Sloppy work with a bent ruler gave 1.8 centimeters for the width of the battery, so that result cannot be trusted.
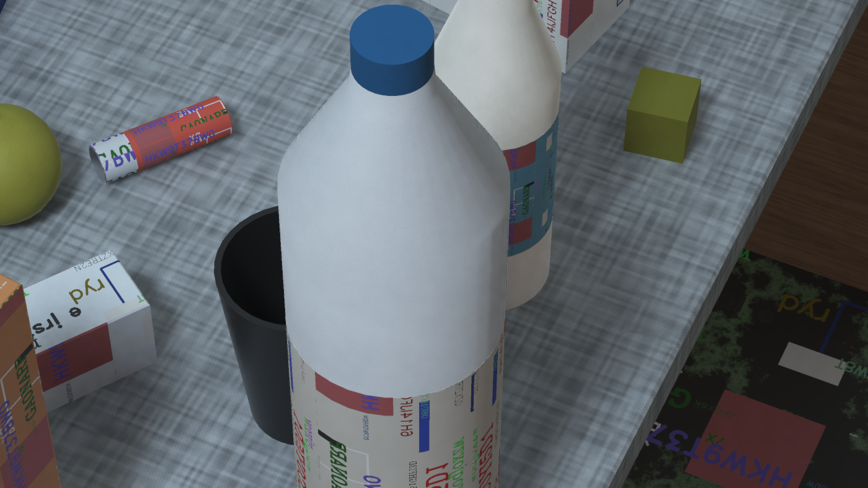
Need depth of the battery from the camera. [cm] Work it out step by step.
True size: about 2.1 cm
Edge pixels: (153, 120), (168, 159)
Size in the image = sqrt((168 - 153)^2 + (159 - 120)^2) = 42 px
Focal length: about 2530 px
Distance from the camera = focal length * true size / size in the image = 2530 * 2.1 / 42 = 126.5 cm
